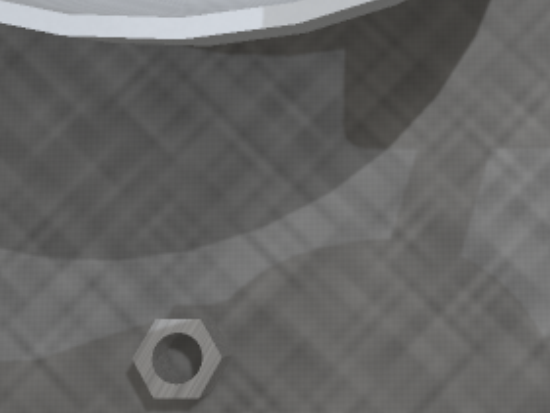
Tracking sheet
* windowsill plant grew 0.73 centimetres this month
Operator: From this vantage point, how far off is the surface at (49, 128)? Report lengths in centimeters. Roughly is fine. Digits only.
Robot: 15
